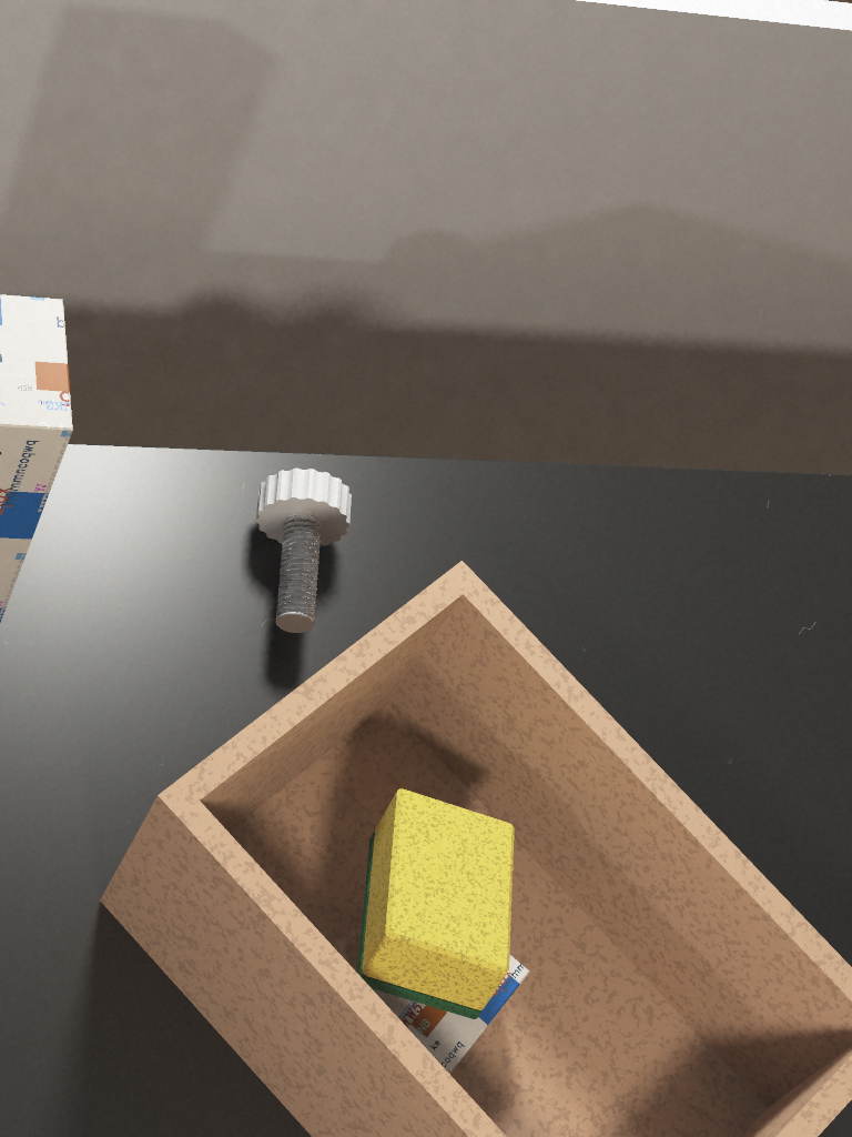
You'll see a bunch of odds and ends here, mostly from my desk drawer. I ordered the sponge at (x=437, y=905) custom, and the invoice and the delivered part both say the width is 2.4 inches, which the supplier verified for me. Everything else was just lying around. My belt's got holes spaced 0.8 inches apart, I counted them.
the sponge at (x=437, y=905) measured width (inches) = 2.4
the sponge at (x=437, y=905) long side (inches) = 3.4
